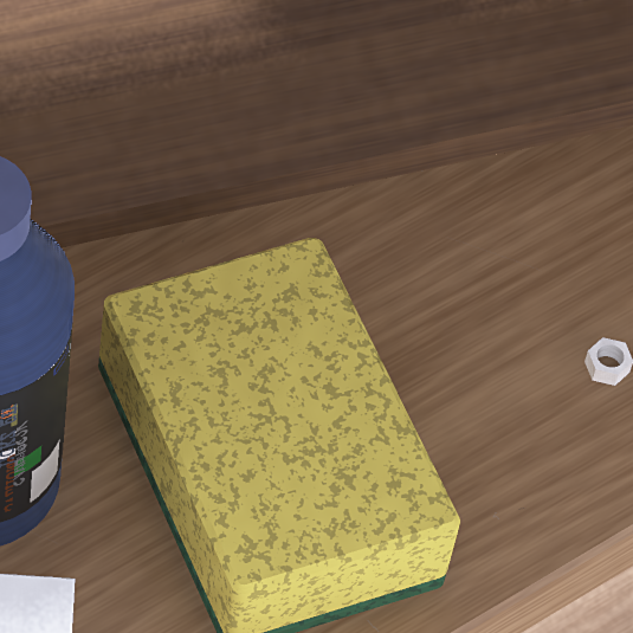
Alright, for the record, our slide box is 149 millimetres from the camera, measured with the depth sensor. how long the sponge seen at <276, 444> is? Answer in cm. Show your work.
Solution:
Distance from the camera ≈ 109.2 cm
Opposite edges: (201, 269), (355, 613)
Apparent size = √((355 - 201)² + (613 - 269)²) = 377 px
Focal length ≈ 3500 px
Actual size = distance from the camera · apparent size / focal length = 109.2 · 377 / 3500 = 11.8 cm
